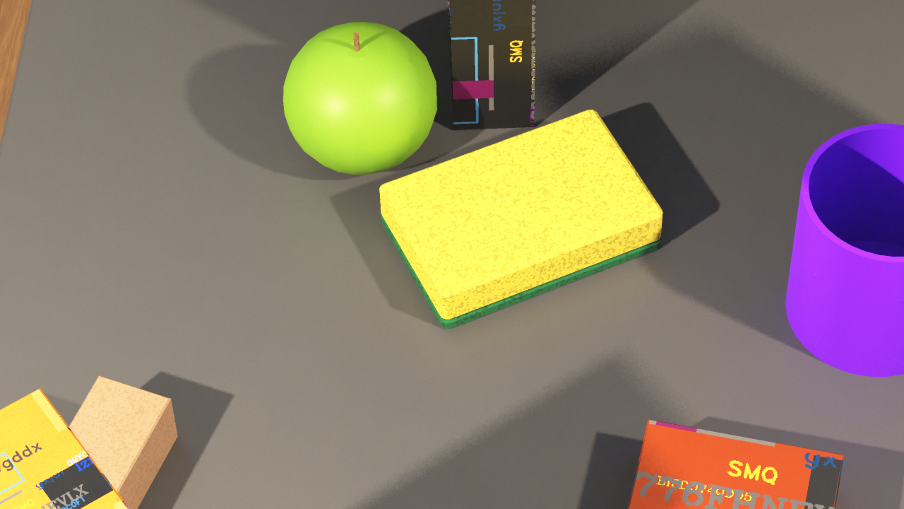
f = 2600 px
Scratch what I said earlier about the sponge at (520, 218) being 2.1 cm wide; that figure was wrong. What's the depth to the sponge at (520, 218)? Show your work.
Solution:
True size ≈ 7.5 cm
Edge pixels: (494, 144), (549, 290)
Apparent size = sqrt((549 - 494)^2 + (290 - 144)^2) = 156 px
Distance from the camera = focal length * true size / apparent size = 2600 * 7.5 / 156 = 125.0 cm
